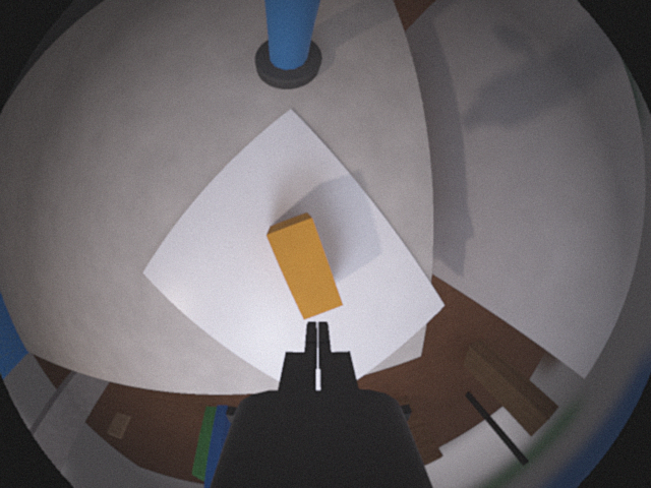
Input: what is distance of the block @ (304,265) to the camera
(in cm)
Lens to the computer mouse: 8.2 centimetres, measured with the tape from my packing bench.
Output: 23.8 cm
